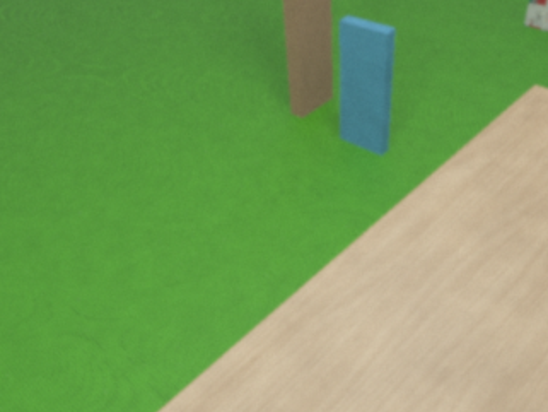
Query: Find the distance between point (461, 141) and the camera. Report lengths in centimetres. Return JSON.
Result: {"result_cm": 207.4}
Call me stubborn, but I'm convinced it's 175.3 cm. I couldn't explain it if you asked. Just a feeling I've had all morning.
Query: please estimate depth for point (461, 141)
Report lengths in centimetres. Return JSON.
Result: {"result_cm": 207.4}
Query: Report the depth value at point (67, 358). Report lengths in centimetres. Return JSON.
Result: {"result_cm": 149.7}
